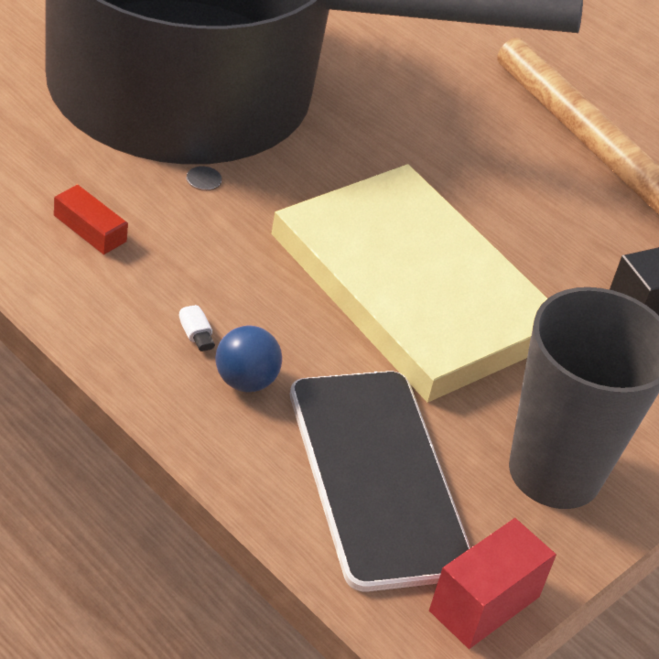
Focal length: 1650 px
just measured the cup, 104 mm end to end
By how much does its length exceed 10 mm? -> 94 mm.
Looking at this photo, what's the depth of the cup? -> About 720 mm.
